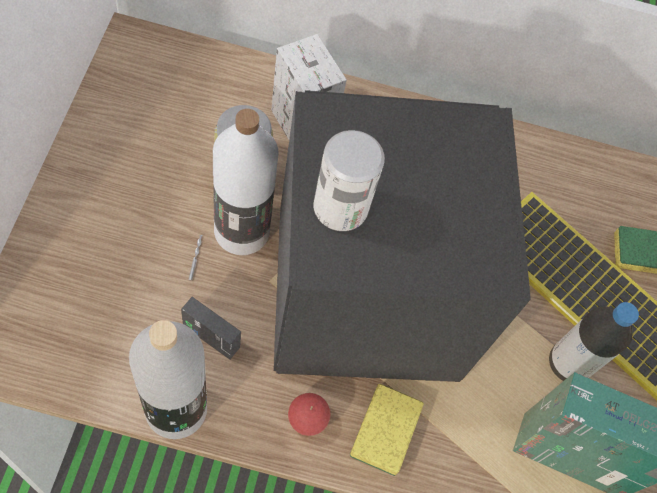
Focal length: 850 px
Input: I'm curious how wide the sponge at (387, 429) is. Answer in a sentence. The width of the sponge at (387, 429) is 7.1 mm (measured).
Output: It looks closer to 7.1 cm, so I'd double-check that 7.1 mm.
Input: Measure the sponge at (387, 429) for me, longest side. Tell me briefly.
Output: 11.3 cm end to end.
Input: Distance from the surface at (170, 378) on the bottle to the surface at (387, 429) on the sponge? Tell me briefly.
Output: Just about 36.6 cm.
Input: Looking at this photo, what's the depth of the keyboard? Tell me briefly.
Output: 136.4 cm, roughly.
